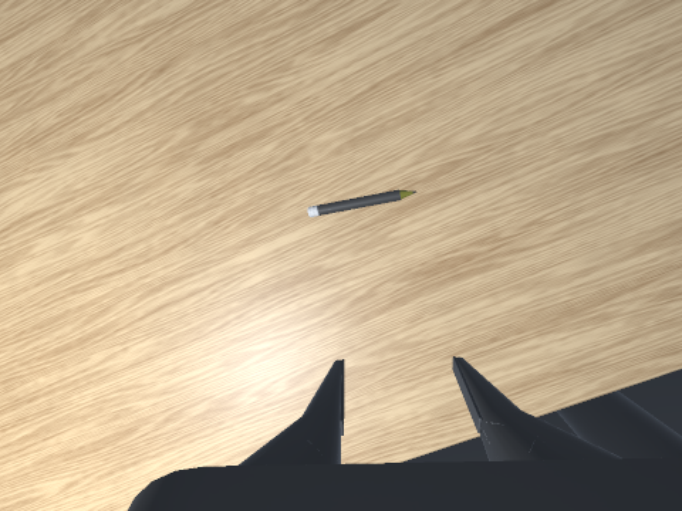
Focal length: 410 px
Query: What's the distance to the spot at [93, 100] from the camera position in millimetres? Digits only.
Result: 483
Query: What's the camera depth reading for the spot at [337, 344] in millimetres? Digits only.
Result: 444
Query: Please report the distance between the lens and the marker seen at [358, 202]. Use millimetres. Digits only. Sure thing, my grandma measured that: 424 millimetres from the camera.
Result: 424
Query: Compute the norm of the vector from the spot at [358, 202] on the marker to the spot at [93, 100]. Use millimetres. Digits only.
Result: 337
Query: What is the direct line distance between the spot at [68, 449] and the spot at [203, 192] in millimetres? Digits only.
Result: 354
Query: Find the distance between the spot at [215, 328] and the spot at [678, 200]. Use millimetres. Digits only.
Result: 482
